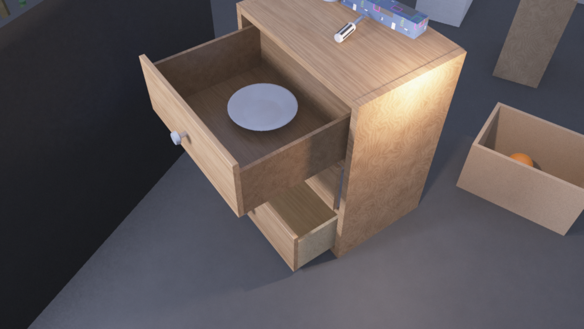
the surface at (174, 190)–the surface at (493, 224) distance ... 34.5 in
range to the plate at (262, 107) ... 44.5 in
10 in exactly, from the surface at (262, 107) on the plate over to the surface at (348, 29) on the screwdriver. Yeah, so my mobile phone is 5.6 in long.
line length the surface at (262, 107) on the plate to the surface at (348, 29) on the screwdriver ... 10 in
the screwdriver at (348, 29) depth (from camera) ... 40.4 in
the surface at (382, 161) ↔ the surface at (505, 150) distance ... 23.8 in
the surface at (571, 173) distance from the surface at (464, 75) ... 57.7 in
